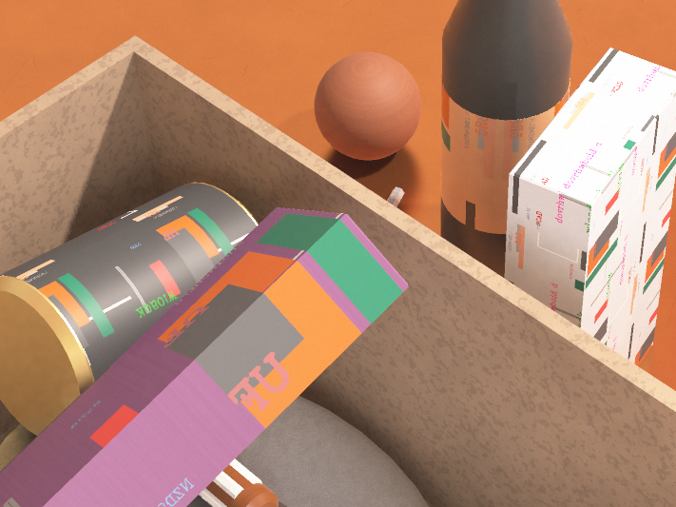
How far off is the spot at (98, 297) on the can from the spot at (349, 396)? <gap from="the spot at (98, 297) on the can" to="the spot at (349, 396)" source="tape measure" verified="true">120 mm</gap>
120 mm
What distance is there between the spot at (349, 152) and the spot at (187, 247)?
180 mm
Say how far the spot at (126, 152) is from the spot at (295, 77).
168 mm
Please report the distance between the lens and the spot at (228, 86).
788 mm
